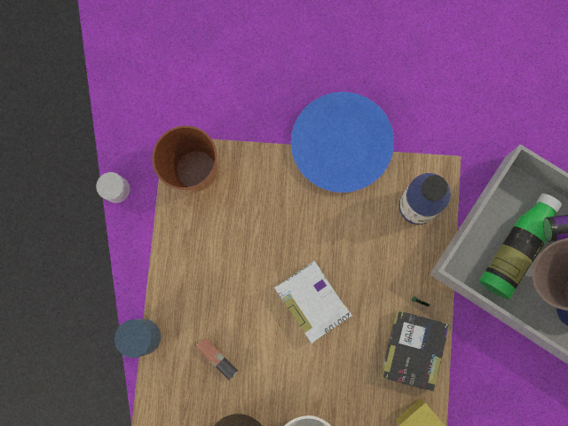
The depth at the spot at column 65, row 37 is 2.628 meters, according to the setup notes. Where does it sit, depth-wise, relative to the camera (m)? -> 2.628 meters
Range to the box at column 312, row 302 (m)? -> About 1.274 meters
